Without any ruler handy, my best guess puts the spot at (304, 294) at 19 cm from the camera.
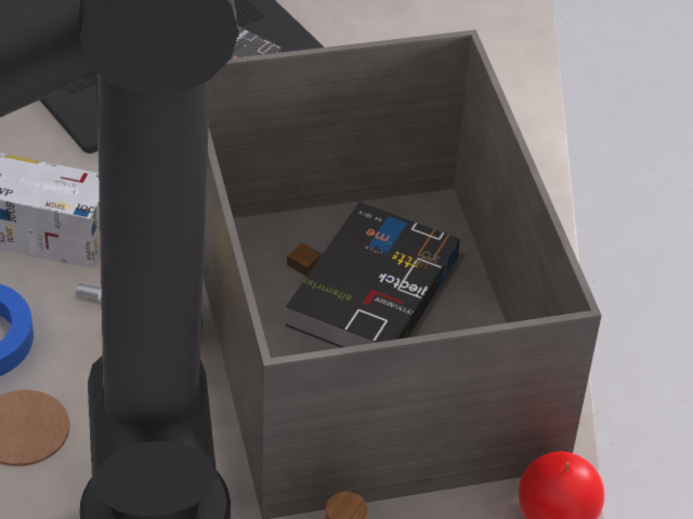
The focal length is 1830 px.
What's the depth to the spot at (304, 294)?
186 cm or so.
